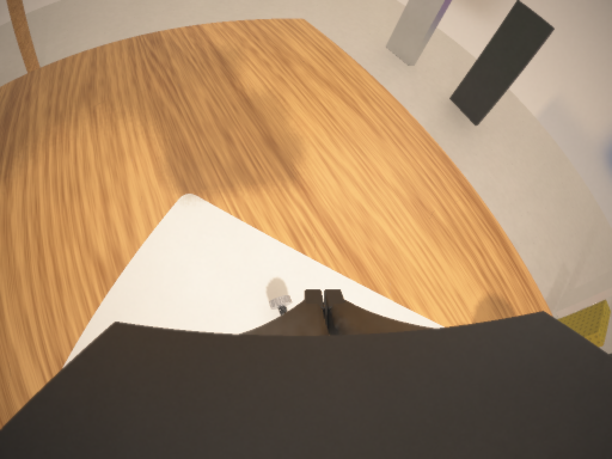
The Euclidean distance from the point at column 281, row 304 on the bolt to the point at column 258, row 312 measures 0.025 meters.
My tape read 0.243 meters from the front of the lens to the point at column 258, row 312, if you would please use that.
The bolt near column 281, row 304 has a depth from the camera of 0.234 meters.
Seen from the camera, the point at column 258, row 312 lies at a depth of 0.243 meters.
